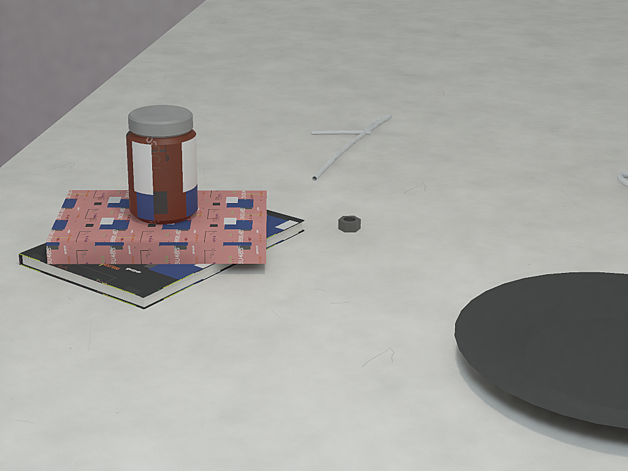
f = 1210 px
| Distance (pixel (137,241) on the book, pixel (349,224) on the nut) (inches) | 8.7 |
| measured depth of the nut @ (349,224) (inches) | 46.1 |
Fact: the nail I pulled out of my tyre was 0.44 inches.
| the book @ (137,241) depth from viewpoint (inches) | 41.8 |
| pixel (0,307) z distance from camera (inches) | 39.7 |
